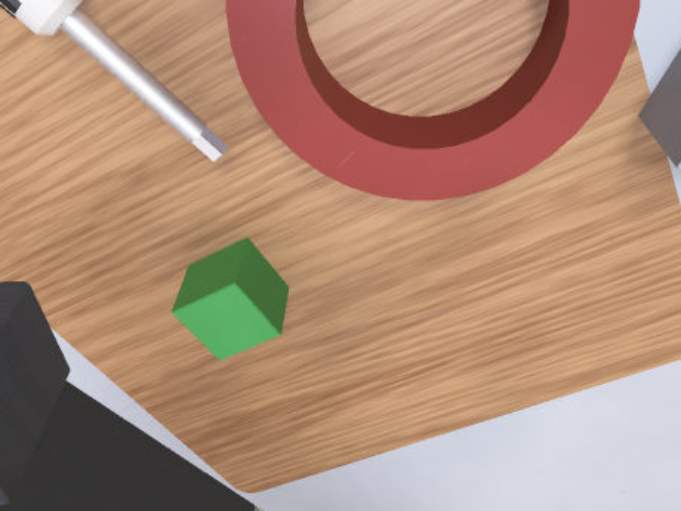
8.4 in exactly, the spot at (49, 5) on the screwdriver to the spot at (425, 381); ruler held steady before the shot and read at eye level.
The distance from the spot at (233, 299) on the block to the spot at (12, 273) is 4.1 in.
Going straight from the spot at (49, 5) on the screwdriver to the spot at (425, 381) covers 8.4 in.
